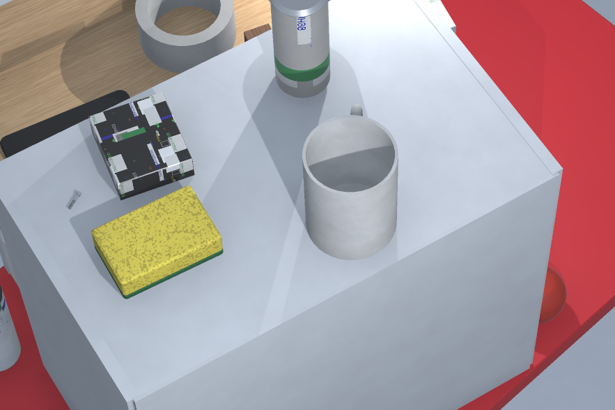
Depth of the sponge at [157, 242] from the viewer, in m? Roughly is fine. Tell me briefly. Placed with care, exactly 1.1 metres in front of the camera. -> I'll go with the given 1.1 metres.
